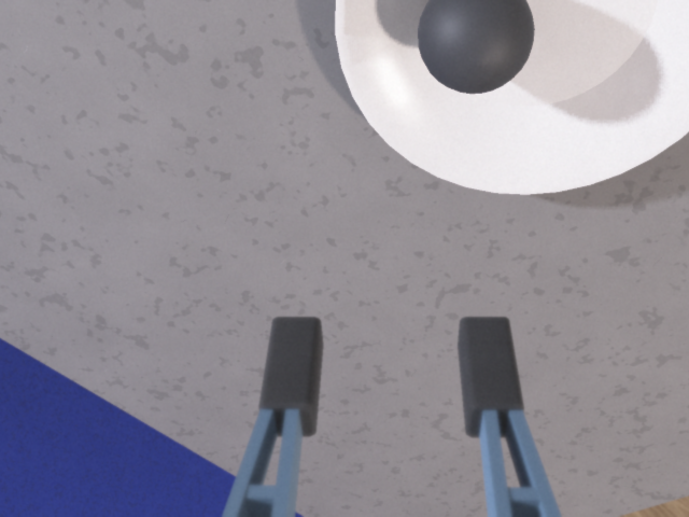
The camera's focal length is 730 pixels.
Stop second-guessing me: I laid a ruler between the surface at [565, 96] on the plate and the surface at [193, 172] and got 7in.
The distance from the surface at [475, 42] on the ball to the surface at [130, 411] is 14.4in.
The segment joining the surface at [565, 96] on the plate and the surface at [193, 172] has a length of 7in.
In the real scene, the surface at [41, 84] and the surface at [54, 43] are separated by 0.9in, point to point.
